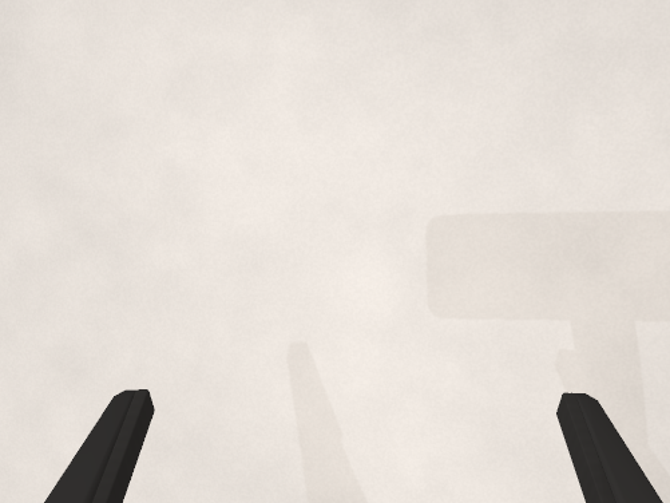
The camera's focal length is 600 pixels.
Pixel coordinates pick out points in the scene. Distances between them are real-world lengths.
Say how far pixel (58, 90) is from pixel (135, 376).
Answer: The segment joining pixel (58, 90) and pixel (135, 376) has a length of 8.9 cm.
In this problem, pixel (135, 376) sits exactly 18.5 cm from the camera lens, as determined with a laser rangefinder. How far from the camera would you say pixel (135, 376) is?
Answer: Pixel (135, 376) is at a depth of 18.5 cm.
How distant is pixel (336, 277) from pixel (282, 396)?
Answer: As the crow flies, pixel (282, 396) to pixel (336, 277) is 3.9 cm.
